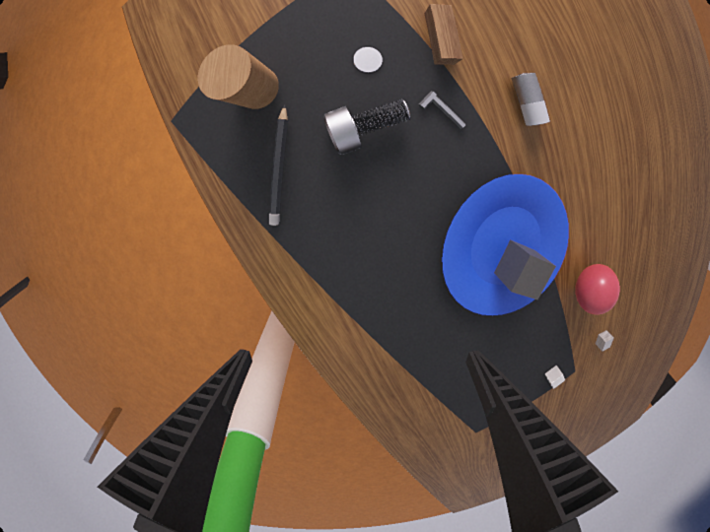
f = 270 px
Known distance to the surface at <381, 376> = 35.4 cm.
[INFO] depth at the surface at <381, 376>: 35.4 cm
